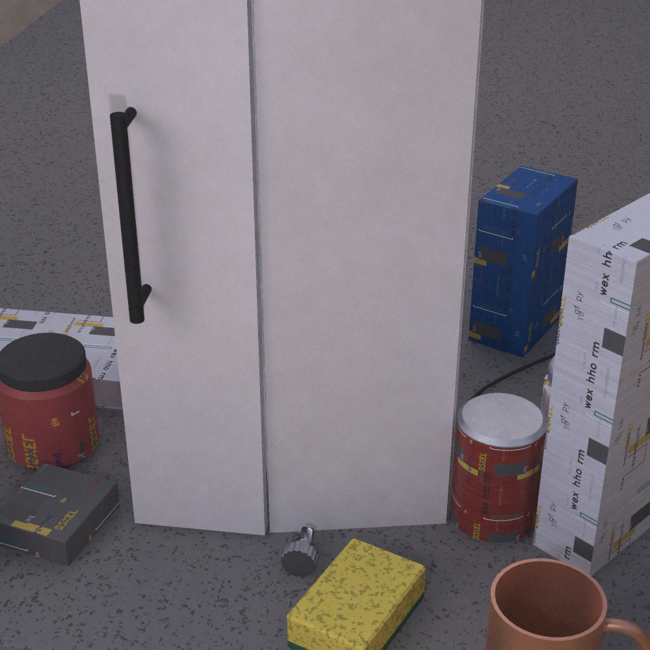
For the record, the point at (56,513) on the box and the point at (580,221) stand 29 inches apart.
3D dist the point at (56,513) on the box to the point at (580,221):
29 inches
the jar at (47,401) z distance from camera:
38 inches
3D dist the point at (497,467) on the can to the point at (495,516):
2 inches
